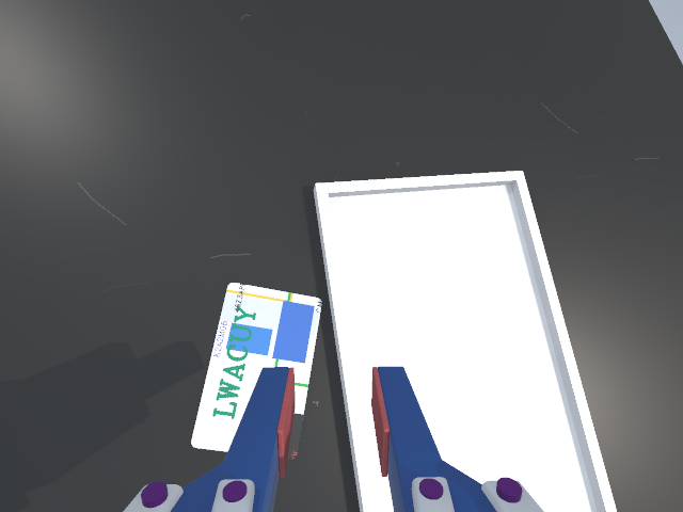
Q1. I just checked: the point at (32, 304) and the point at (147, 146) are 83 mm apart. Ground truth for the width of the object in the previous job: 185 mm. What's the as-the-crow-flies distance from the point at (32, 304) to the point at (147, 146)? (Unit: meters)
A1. 0.083

